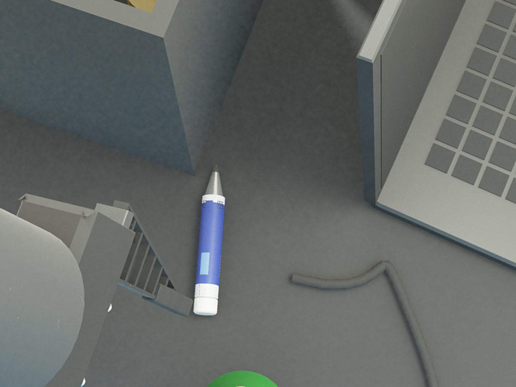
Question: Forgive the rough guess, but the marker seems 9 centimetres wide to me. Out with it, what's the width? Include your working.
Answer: Distance from the camera ≈ 61.2 cm
Opposite edges: (199, 238), (221, 240)
Span in the image = √((221 − 199)² + (240 − 238)²) = 22 px
Focal length ≈ 950 px
Real span = distance from the camera × span in the image / focal length = 61.2 × 22 / 950 = 1.4 cm
